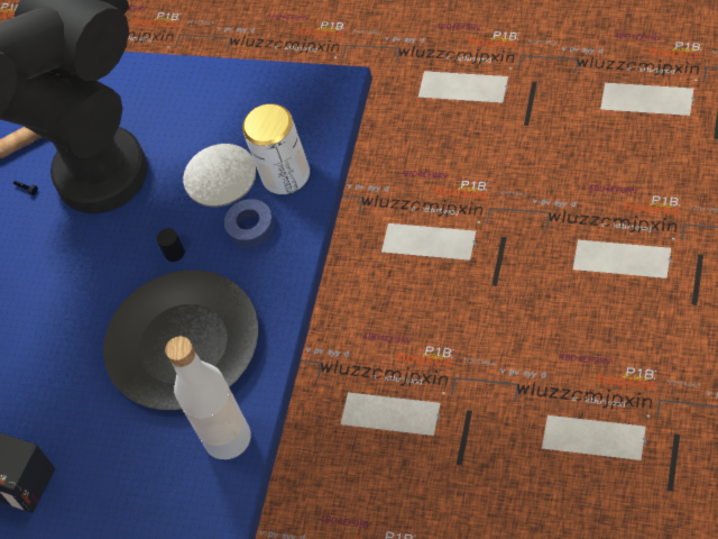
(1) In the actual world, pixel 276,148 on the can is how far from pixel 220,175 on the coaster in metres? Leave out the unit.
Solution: 0.15
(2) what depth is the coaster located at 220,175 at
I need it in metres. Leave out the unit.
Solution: 2.33
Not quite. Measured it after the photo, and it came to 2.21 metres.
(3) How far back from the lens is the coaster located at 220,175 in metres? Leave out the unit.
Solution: 2.21
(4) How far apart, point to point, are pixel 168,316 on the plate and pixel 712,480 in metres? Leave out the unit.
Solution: 1.06
